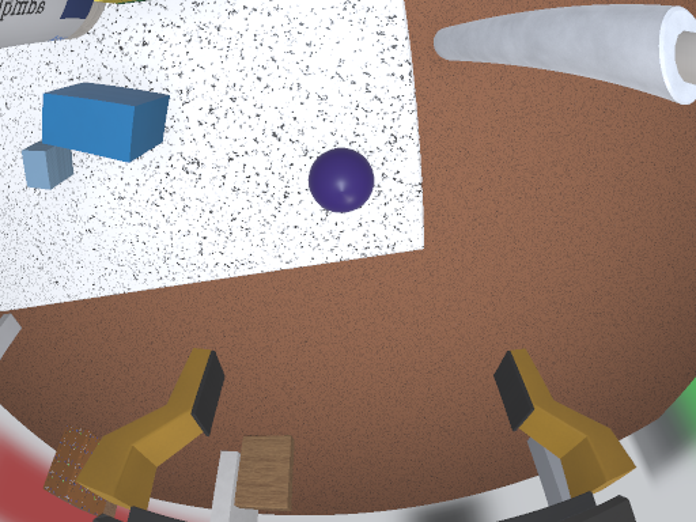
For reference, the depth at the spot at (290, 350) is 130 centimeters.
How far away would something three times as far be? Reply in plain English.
That comes to 390 centimeters.
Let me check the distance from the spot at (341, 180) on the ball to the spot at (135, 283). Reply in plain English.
I get 22.4 centimeters.
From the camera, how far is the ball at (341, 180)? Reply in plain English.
It's 17.6 centimeters away.
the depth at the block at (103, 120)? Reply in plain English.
Depth: 13.7 centimeters.
